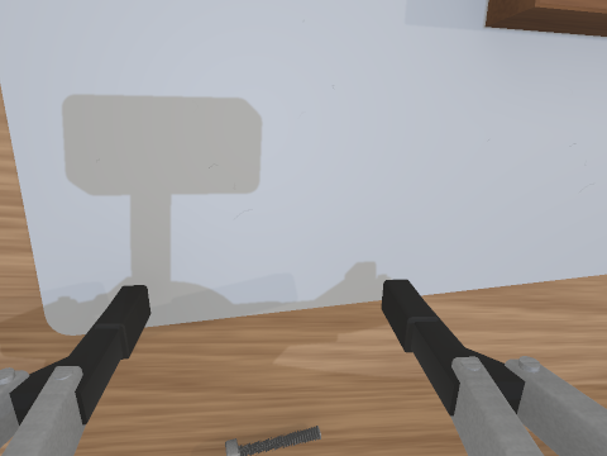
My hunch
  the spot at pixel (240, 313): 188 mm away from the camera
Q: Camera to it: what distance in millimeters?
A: The spot at pixel (240, 313) sits about 164 mm away.
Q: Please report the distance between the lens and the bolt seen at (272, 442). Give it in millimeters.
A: Maybe 175 mm.
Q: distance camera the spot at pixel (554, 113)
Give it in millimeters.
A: Depth: 181 mm.
